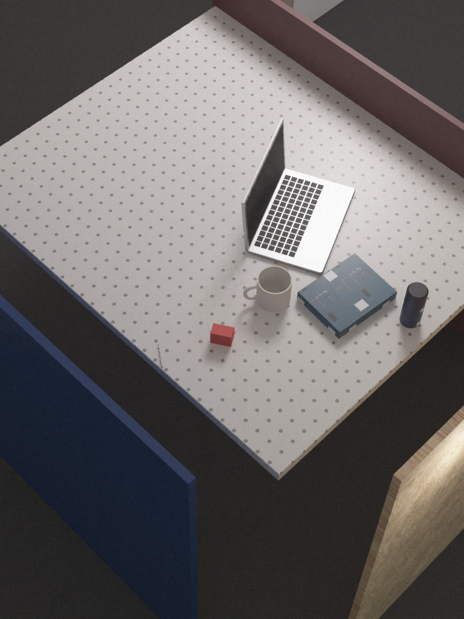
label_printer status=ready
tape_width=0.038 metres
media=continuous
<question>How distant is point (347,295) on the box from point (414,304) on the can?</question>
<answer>0.19 metres</answer>
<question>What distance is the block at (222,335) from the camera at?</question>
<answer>2.76 metres</answer>
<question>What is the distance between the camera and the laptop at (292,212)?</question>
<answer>3.02 metres</answer>
